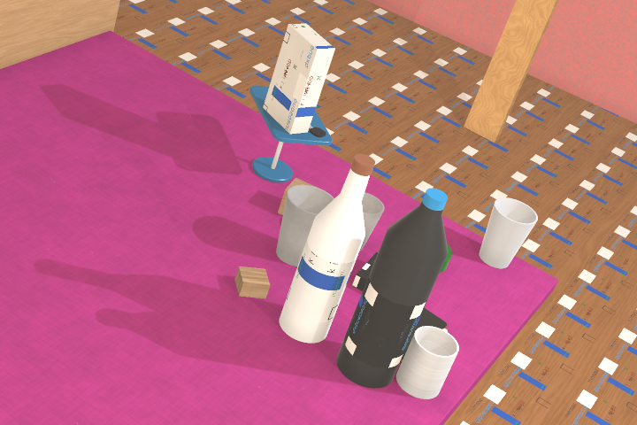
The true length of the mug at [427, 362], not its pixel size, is 0.11 m.
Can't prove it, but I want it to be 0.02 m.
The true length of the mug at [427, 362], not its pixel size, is 0.11 m.
